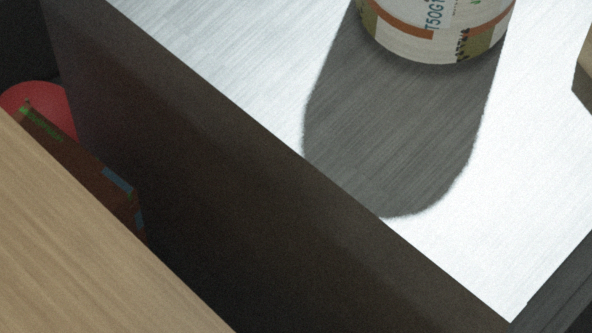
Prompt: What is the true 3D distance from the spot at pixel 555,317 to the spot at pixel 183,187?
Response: 27.6 centimetres

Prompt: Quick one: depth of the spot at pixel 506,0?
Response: 54.3 centimetres

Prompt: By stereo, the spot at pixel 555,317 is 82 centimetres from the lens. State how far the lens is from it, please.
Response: 82 centimetres

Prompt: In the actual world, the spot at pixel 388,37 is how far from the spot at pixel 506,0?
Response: 5.5 centimetres

